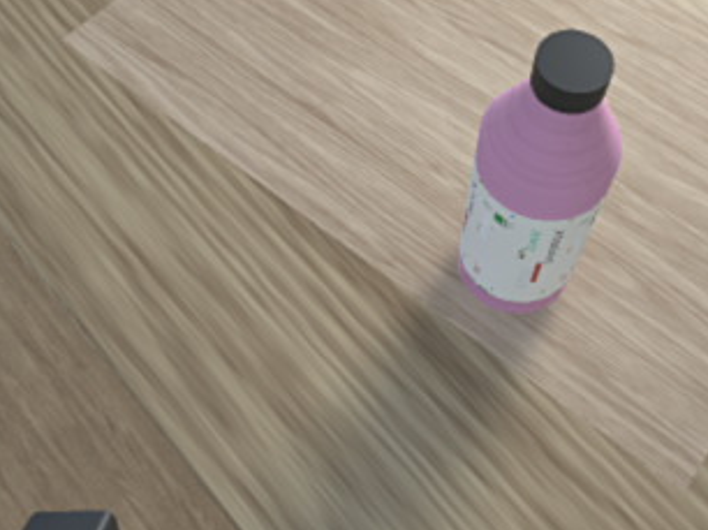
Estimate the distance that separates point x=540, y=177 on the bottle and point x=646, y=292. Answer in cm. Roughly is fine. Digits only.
15

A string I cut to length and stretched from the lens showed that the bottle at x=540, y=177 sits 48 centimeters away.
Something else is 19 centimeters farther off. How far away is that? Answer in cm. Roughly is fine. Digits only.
67

